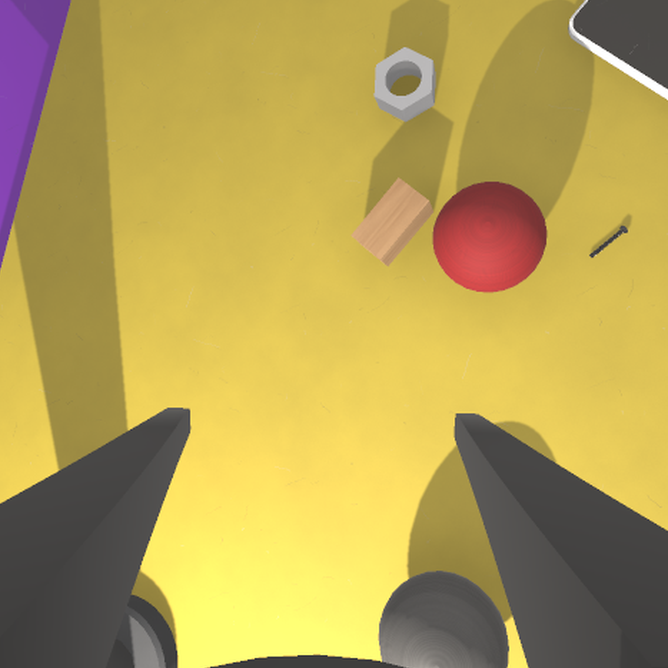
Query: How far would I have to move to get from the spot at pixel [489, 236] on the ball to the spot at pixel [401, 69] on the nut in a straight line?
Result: 155mm
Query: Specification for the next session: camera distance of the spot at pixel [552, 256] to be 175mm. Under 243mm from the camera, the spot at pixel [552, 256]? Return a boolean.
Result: false
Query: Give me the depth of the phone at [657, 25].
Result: 378mm
